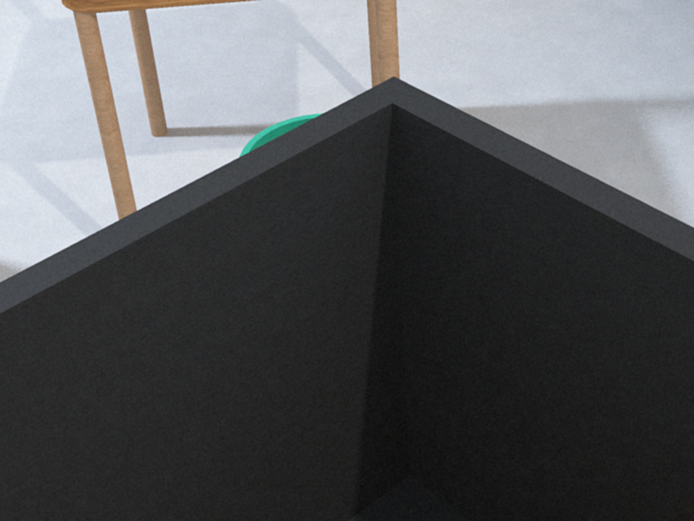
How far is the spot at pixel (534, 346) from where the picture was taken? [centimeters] 38.5 centimetres.
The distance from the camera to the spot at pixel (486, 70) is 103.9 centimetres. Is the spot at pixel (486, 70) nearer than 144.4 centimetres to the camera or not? Yes.
